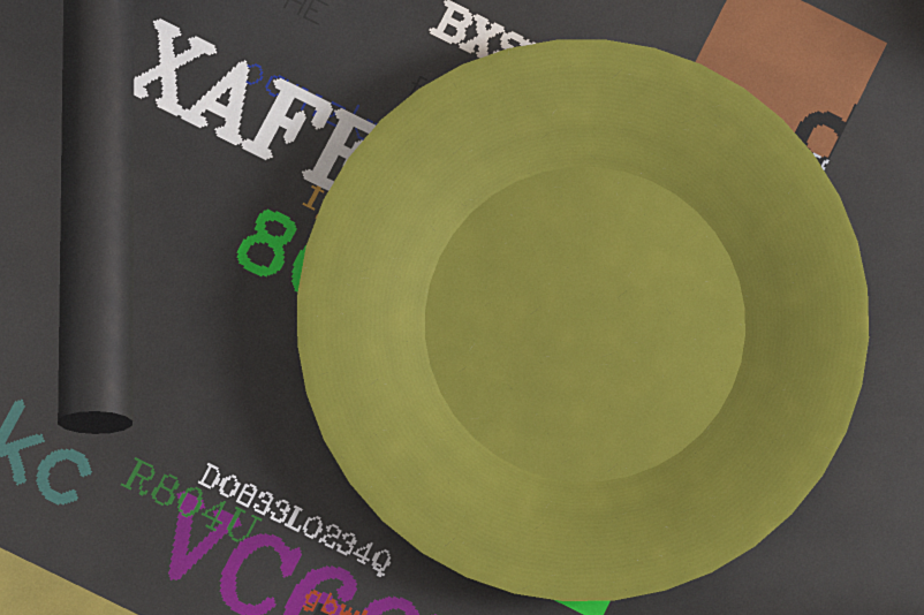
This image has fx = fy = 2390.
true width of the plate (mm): 197
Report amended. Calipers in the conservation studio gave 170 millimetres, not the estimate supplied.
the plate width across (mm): 170
